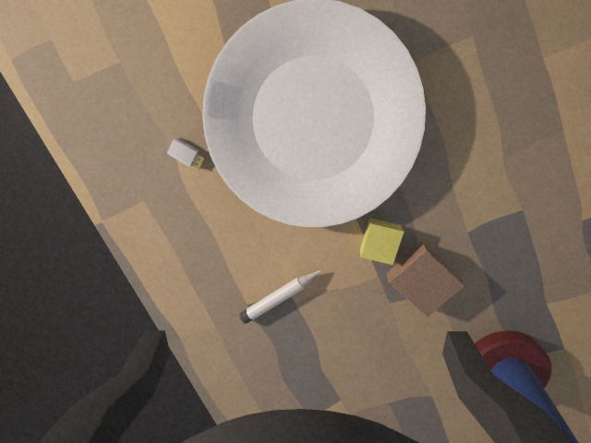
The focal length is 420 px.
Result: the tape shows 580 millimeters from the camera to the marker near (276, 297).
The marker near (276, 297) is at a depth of 580 millimeters.
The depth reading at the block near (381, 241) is 531 millimeters.
